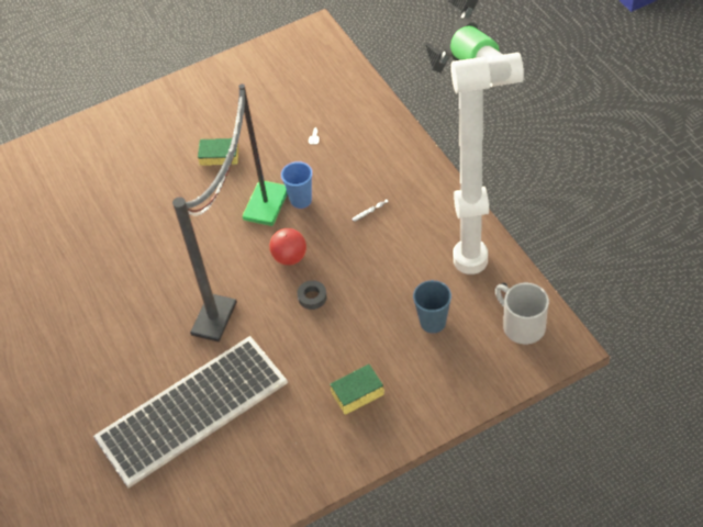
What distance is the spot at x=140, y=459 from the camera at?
2.17 metres.
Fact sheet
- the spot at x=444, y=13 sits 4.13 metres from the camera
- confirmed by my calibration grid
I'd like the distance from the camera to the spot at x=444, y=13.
4.13 metres.
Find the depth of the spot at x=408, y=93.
3.91 metres.
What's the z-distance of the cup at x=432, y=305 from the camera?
2.27 metres.
